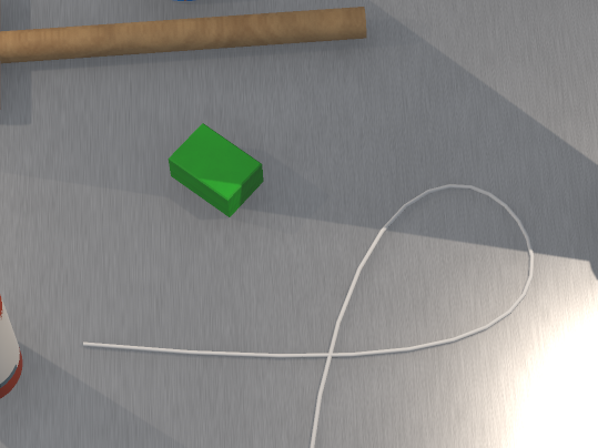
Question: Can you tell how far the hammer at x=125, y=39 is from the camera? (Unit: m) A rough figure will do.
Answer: 1.5

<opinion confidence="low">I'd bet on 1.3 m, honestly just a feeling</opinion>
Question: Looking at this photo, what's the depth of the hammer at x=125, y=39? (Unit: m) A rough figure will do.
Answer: 1.5

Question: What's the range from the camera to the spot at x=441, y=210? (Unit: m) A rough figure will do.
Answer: 1.4

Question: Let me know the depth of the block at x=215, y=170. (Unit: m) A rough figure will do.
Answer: 1.4

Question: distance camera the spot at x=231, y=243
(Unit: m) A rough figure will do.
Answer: 1.4

